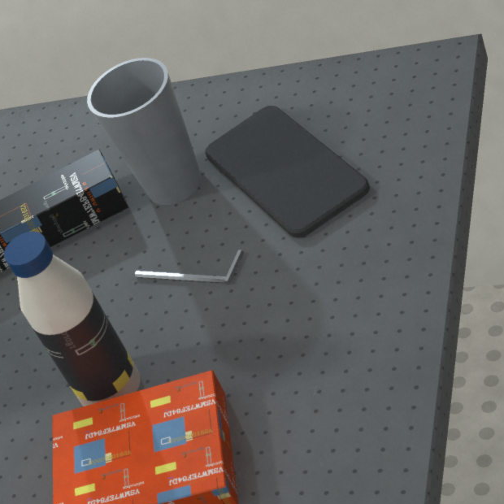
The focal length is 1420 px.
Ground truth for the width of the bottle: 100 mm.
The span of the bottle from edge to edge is 100 mm.
